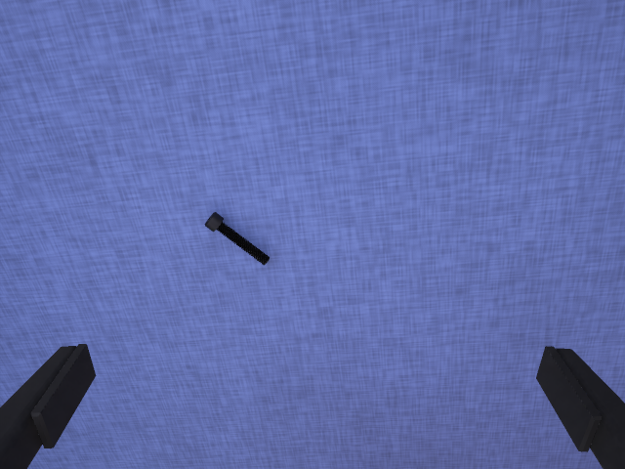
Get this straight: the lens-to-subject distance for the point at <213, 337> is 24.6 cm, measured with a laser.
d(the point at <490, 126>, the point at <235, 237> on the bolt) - 12 cm
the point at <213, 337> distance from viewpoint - 24.6 cm
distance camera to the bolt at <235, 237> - 21.1 cm
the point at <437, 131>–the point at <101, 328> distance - 19.9 cm
